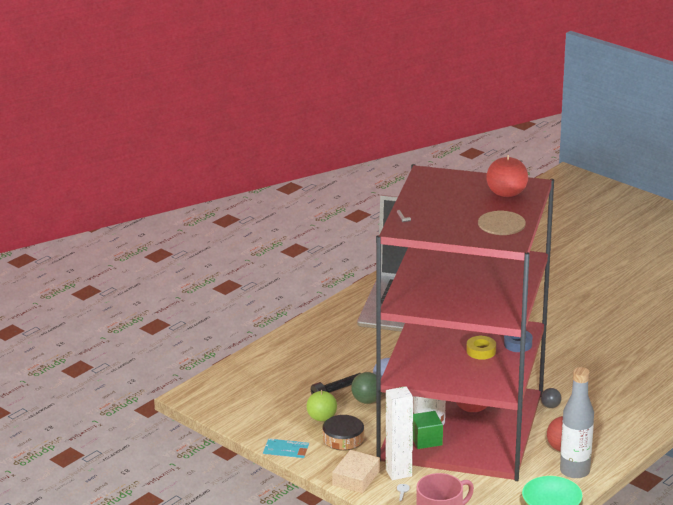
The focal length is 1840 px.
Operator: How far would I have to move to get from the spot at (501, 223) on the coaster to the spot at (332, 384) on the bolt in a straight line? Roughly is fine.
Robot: About 0.6 m.
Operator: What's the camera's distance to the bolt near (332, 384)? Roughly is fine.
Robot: 3.9 m, roughly.
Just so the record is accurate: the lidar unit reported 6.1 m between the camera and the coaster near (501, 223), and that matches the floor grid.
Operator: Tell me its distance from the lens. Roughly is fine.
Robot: The stated value is 6.1 m.
